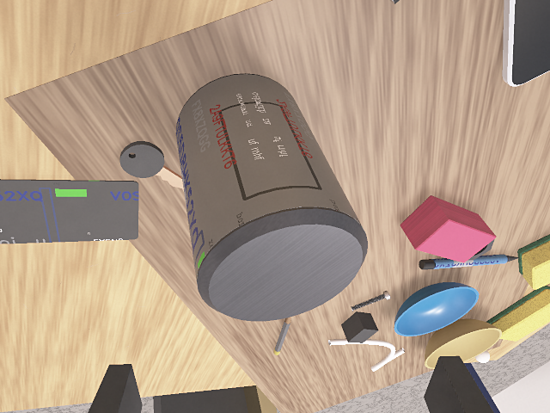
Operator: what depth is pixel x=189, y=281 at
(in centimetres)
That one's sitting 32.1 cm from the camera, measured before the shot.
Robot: 32.1
